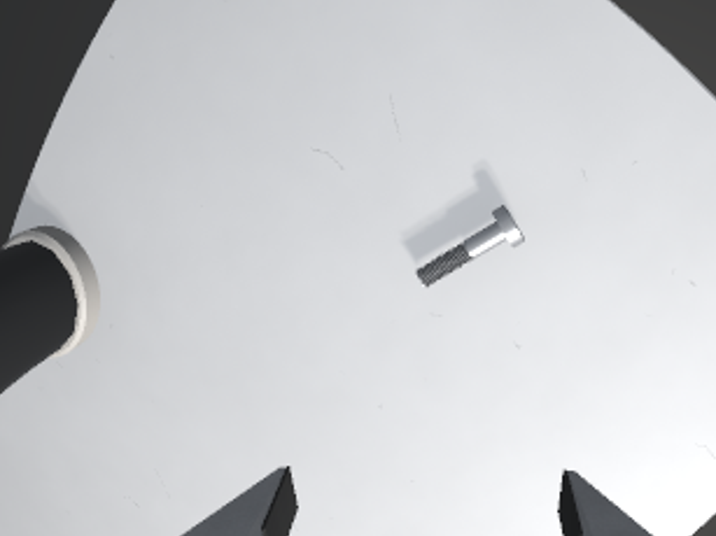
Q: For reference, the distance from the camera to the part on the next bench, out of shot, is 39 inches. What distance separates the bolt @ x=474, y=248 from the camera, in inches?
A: 11.5
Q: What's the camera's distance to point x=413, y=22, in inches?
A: 11.2
